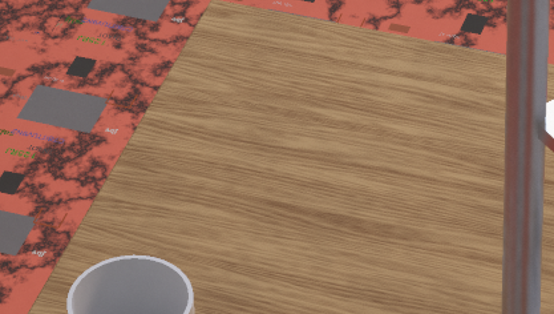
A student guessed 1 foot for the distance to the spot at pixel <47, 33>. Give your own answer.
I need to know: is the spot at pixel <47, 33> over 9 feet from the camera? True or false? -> True
